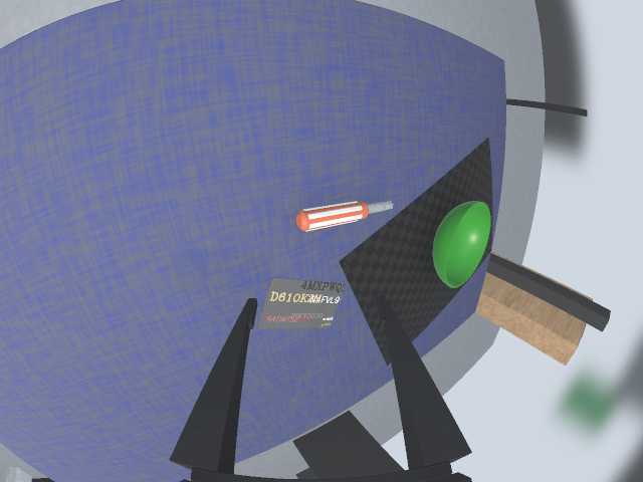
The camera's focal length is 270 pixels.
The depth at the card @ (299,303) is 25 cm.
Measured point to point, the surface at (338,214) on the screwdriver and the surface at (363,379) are 28 cm apart.
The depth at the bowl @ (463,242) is 37 cm.
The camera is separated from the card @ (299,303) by 25 cm.
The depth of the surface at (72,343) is 14 cm.
